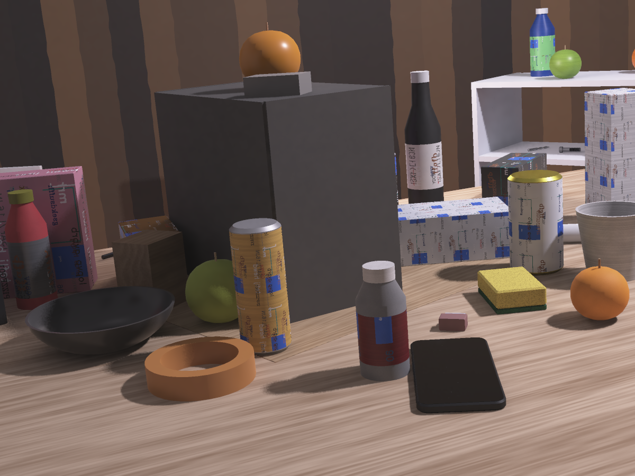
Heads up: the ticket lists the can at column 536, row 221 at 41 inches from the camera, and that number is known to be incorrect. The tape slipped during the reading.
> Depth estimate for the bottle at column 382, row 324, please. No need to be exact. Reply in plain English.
Relative to the camera, the bottle at column 382, row 324 sits at a depth of 33 inches.
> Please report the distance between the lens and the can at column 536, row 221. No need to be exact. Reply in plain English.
Along the camera's viewing axis, the can at column 536, row 221 is 43 inches out.
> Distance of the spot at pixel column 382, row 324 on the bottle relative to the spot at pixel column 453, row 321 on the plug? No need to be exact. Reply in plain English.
A string stretched from the spot at pixel column 453, row 321 on the plug to the spot at pixel column 382, row 324 on the bottle would measure 6 inches.
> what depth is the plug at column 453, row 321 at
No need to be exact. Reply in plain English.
The depth at the plug at column 453, row 321 is 38 inches.
